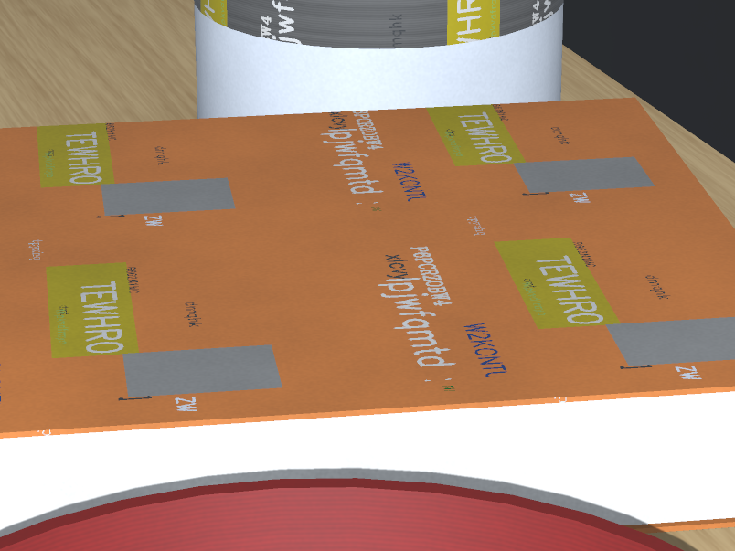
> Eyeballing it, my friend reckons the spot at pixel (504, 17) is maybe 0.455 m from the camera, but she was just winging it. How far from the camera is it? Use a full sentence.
The depth at the spot at pixel (504, 17) is 0.576 m.
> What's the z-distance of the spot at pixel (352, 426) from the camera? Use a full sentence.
Along the camera's viewing axis, the spot at pixel (352, 426) is 0.428 m out.
